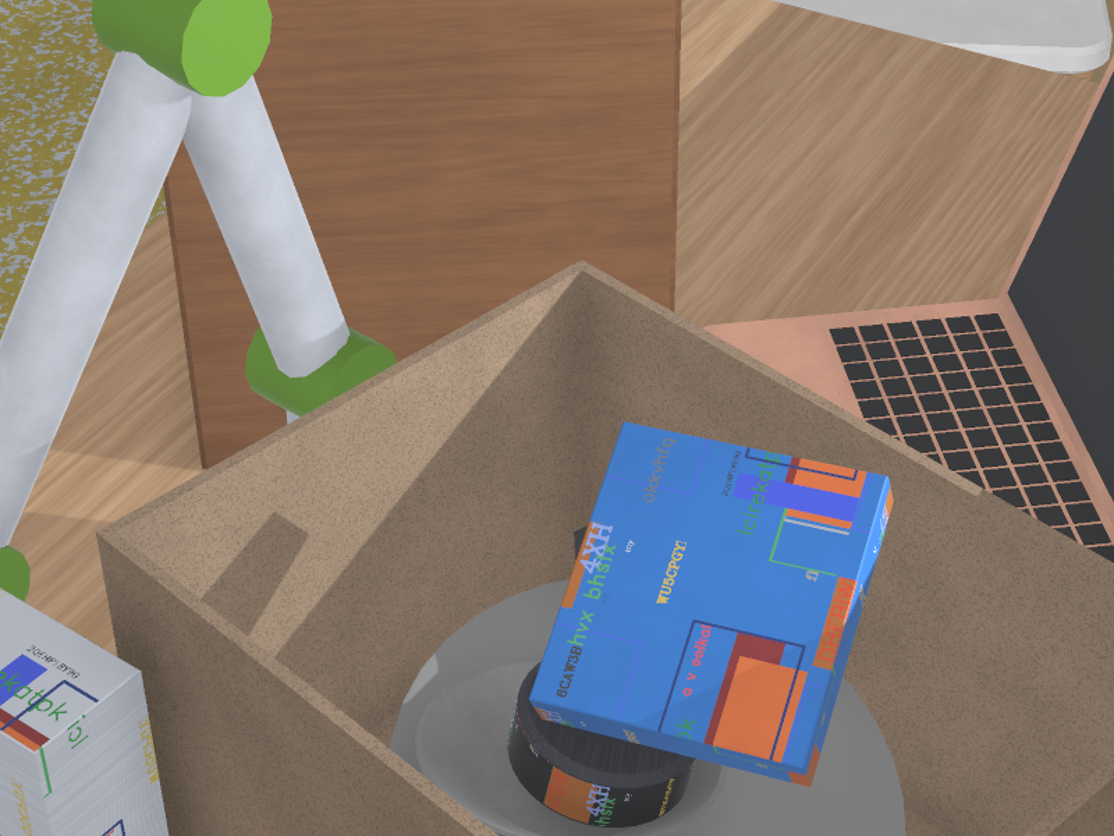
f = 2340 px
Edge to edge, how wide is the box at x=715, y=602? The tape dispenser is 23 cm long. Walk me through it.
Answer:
Distance ≈ 101.8 cm
Opposite edges: (577, 557), (852, 637)
Size in pixels = √((852 − 577)² + (637 − 557)²) = 286 px
Real size = distance × size in pixels ÷ focal length = 101.8 × 286 ÷ 2340 = 12.4 cm
